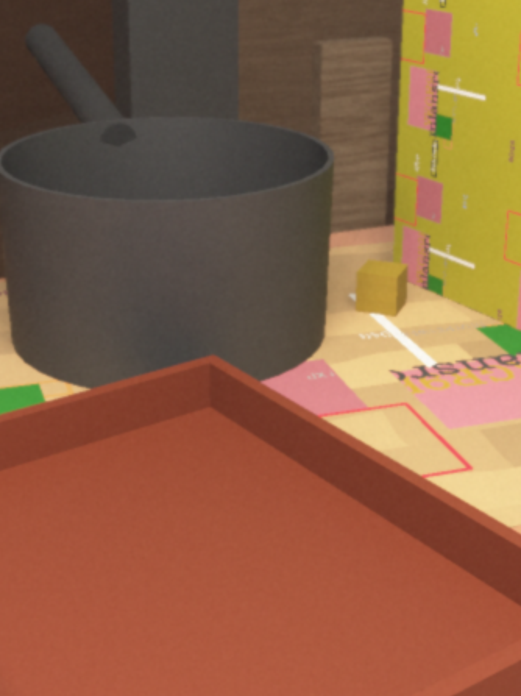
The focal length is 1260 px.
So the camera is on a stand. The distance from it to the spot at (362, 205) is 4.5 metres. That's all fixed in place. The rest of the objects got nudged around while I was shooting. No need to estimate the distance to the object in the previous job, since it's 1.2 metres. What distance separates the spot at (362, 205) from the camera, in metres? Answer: 4.5 metres
